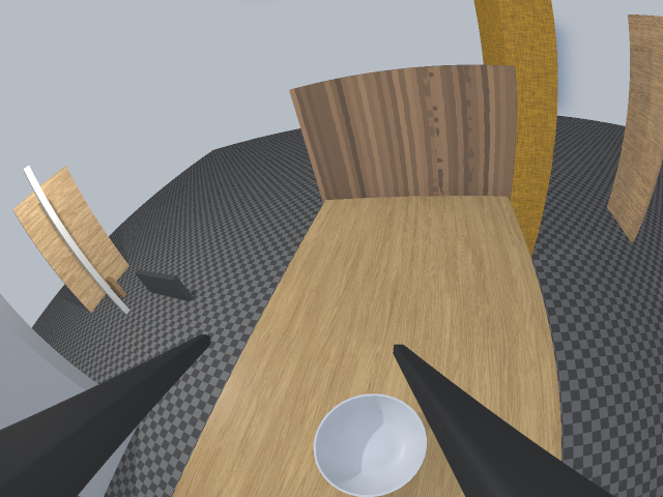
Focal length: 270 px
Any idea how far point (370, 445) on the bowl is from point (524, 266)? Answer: approx 45.1 centimeters
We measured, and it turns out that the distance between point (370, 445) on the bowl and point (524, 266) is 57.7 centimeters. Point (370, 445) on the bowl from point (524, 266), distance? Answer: Based on your figure, 57.7 centimeters.
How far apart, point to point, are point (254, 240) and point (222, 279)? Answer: Straight line: 52.7 centimeters.
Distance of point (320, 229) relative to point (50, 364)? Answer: Straight line: 160.5 centimeters.
